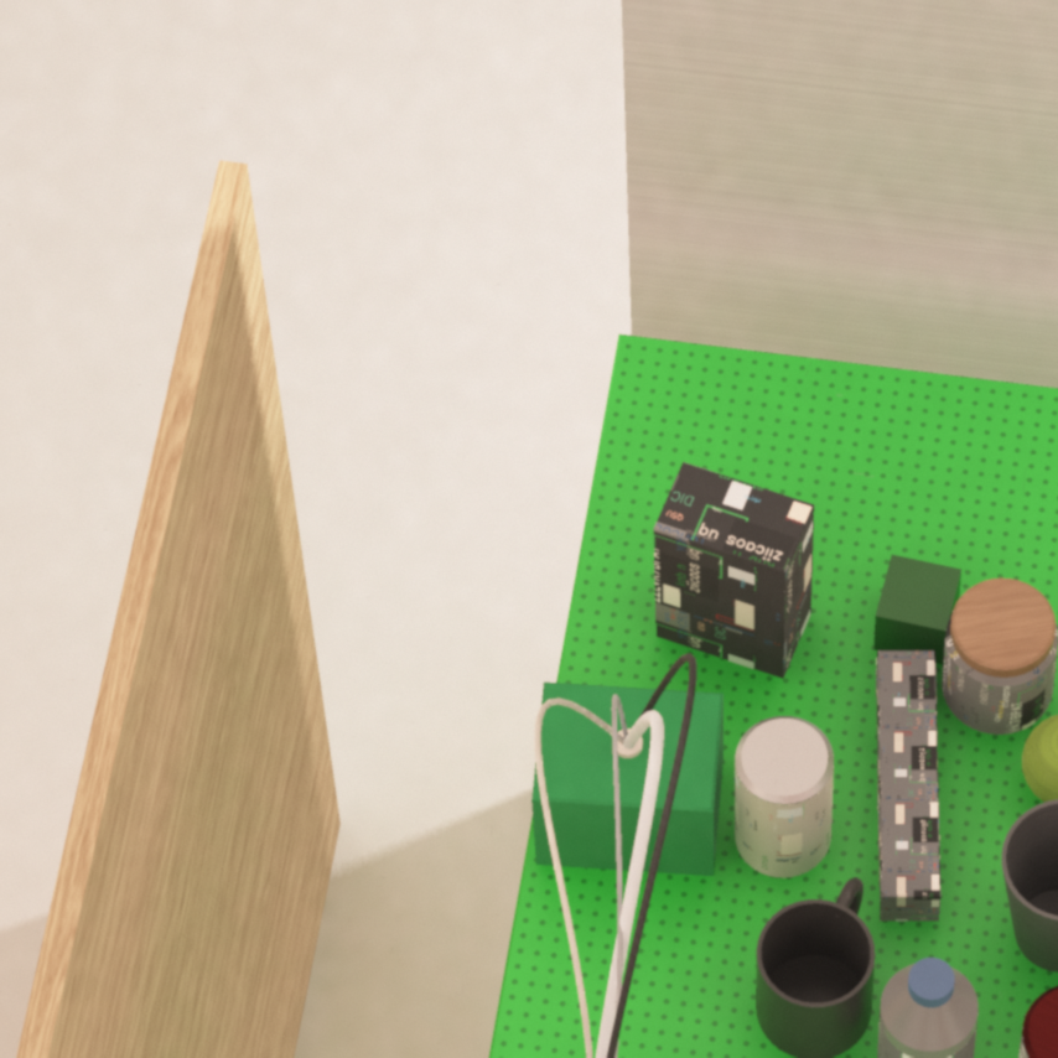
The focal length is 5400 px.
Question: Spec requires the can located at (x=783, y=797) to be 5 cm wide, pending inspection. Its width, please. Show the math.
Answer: Depth ≈ 361.6 cm
Opposite edges: (735, 797), (831, 797)
Size in the image = 831 − 735 = 96 px
True size = depth × size in the image ÷ focal length = 361.6 × 96 ÷ 5400 = 6.4 cm
